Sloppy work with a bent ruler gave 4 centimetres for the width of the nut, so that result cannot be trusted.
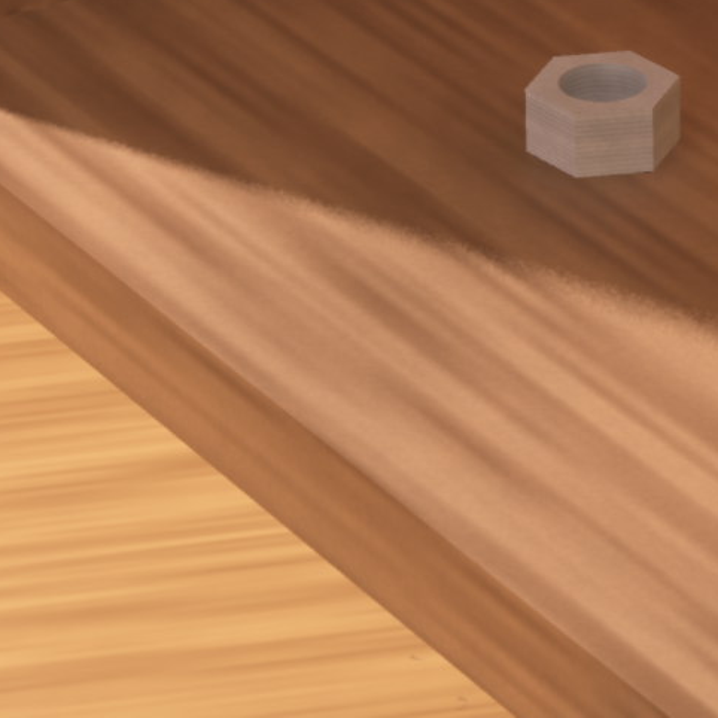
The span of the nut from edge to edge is 2 centimetres.
